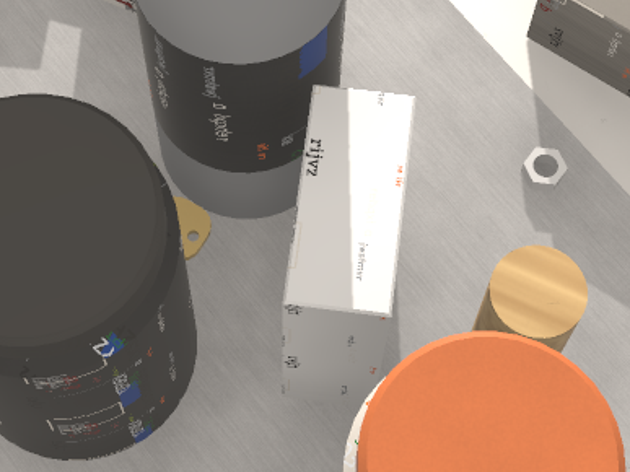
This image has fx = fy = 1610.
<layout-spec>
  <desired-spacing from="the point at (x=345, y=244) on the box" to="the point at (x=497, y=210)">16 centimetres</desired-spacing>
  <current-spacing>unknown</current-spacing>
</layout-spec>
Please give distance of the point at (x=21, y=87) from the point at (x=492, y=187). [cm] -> About 16.6 centimetres.
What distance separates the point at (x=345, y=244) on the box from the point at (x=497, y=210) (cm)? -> Just about 12.1 centimetres.
